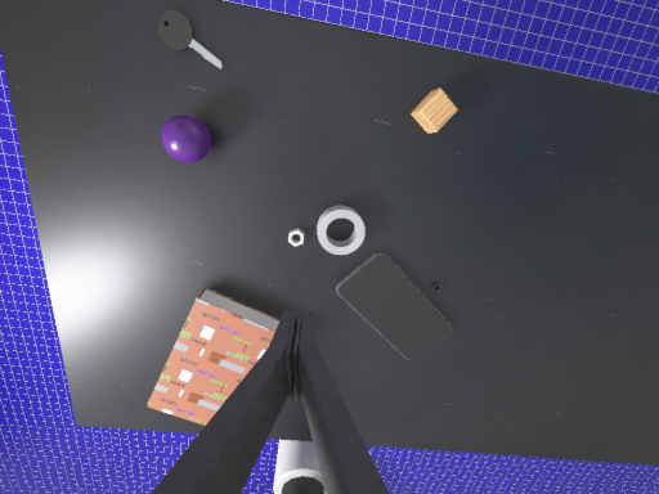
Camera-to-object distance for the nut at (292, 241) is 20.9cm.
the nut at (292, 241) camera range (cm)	20.9
